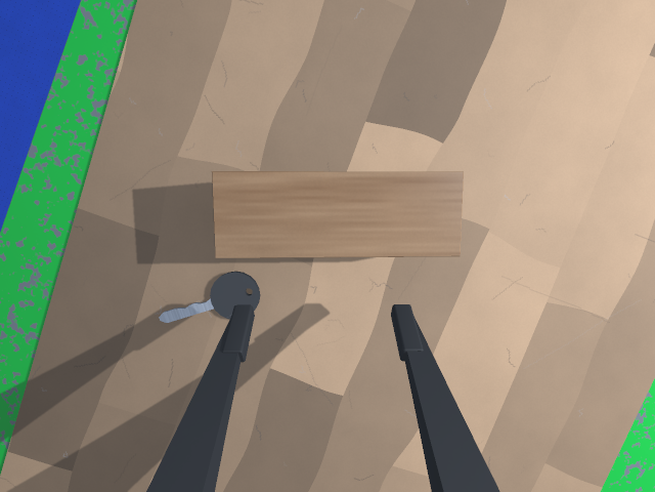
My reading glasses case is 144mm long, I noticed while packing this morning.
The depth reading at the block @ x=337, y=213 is 132mm.
